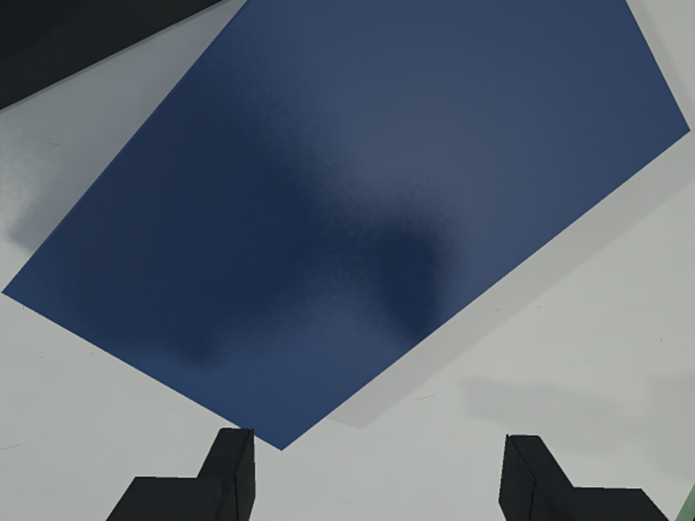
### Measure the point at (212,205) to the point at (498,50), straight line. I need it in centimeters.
9.4 cm

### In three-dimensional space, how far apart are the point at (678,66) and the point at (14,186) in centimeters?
23.7 cm

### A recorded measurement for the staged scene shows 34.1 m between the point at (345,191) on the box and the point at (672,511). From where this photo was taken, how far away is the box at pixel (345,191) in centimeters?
13.9 cm

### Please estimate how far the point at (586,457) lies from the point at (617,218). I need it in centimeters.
15.8 cm

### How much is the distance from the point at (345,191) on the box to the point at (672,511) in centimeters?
About 34.1 cm, going by the photo. Is 34.1 m a typo?

